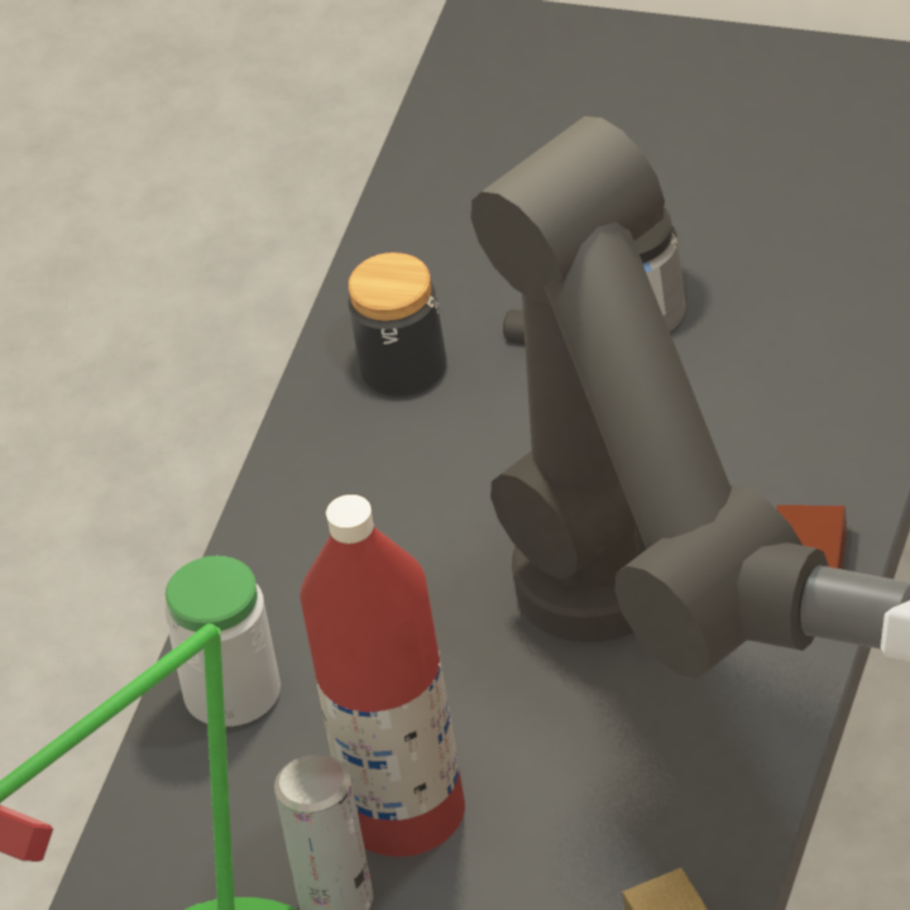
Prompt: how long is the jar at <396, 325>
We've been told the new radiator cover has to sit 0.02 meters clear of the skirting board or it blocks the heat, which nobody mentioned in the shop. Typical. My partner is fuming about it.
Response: 0.11 meters.

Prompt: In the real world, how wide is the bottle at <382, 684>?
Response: 0.09 meters.

